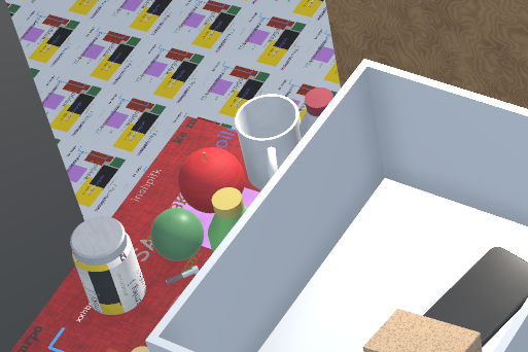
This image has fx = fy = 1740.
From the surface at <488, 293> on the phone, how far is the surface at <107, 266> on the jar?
1.3 ft.

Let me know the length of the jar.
0.3 ft.

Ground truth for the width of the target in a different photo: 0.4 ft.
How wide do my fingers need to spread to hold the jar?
0.2 ft.

